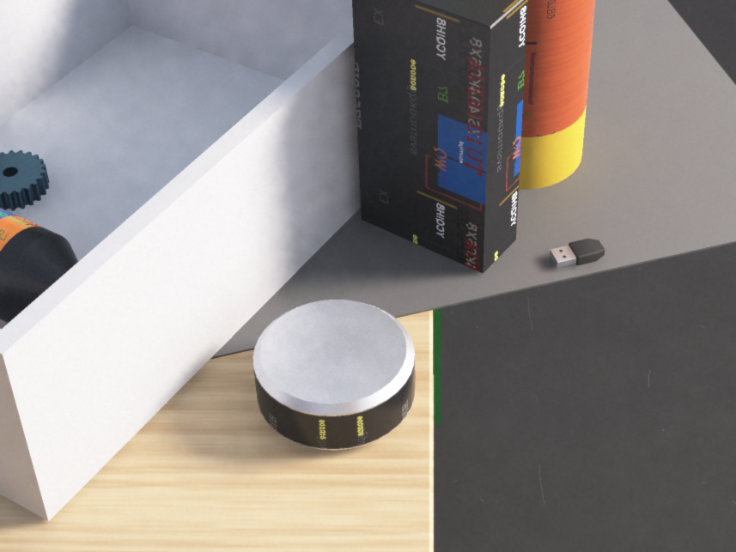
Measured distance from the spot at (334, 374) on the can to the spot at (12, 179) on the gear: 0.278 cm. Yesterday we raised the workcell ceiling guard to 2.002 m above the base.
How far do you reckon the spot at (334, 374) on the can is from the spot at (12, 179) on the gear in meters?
I think there's been a mix-up: it looks like 0.278 m, not 0.278 cm.
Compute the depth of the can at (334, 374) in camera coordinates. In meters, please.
0.791 m
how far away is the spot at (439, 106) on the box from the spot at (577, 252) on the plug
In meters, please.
0.128 m
